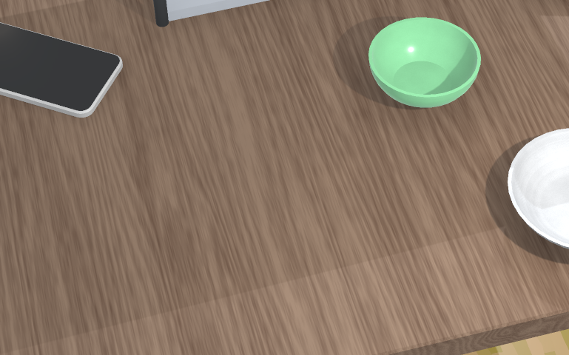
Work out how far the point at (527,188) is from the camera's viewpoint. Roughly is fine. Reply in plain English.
The z-distance from the camera to the point at (527,188) is 111 centimetres.
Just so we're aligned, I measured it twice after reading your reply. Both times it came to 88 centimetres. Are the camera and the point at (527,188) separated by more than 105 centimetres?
no
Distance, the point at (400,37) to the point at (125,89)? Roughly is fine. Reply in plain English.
As the crow flies, the point at (400,37) to the point at (125,89) is 20 centimetres.
